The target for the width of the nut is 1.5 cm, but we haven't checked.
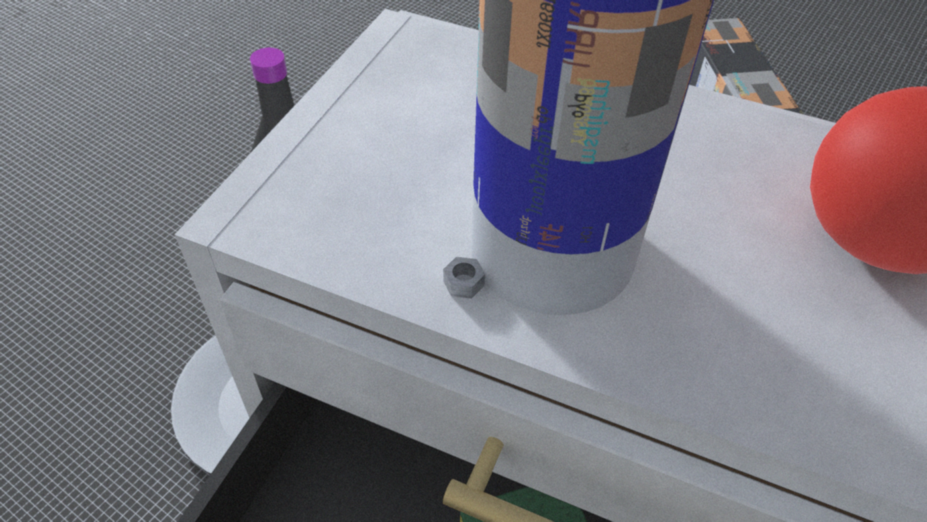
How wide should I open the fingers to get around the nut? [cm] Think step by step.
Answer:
Distance ≈ 32.8 cm
Edge pixels: (443, 275), (484, 279)
Apparent size = √((484 − 443)² + (279 − 275)²) = 41 px
Focal length ≈ 760 px
True size = distance × apparent size ÷ focal length = 32.8 × 41 ÷ 760 = 1.8 cm
